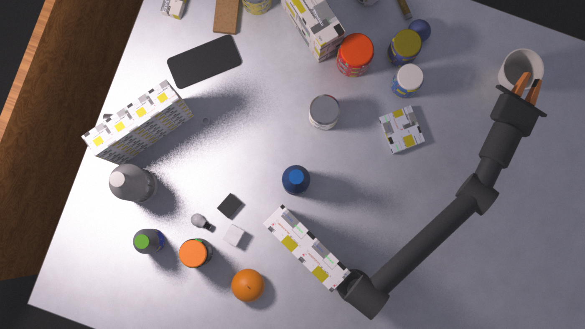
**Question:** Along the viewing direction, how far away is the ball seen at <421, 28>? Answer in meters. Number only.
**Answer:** 2.2

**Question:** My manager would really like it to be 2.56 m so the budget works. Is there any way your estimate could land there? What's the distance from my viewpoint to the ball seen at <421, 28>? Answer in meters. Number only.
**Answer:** 2.2

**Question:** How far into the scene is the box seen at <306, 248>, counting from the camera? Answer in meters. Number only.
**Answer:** 1.93

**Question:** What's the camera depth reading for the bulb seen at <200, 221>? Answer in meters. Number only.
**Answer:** 2.19

